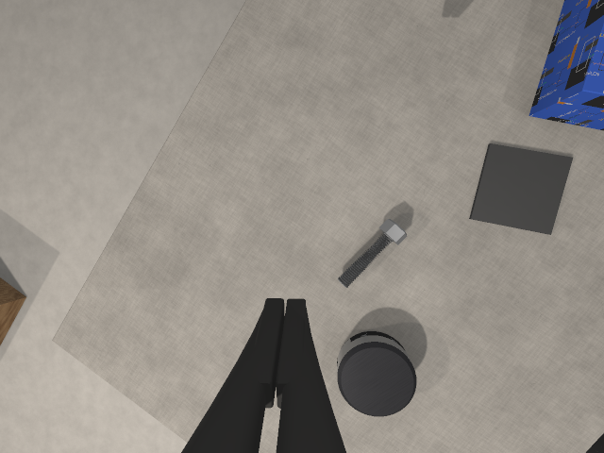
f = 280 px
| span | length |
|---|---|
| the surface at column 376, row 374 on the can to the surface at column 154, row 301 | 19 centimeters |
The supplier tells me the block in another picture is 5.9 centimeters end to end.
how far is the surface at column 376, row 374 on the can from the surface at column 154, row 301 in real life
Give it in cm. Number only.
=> 19
